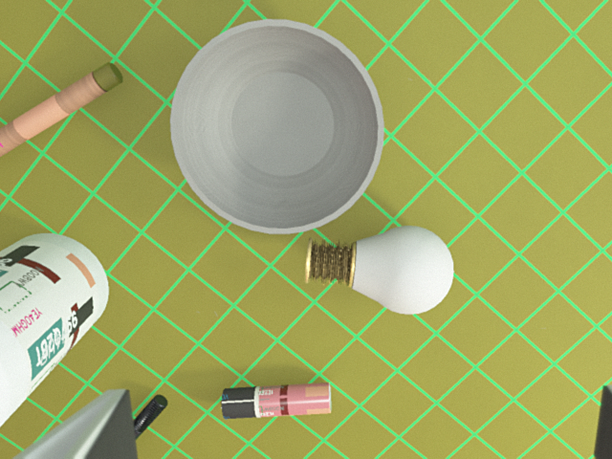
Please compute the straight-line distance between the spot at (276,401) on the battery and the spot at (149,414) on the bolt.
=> 0.08 meters
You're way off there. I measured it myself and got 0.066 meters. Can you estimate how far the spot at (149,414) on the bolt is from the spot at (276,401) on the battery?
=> 0.066 meters
